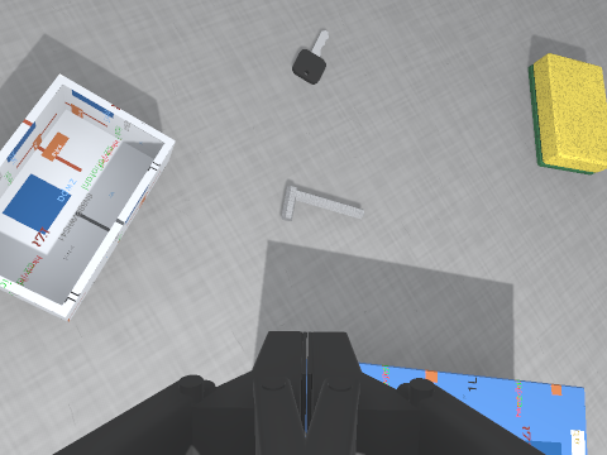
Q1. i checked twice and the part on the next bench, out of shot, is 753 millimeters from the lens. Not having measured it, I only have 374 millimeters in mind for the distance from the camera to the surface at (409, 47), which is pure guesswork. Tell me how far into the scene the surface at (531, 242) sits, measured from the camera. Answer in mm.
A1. 455

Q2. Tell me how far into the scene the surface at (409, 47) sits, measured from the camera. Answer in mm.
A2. 457

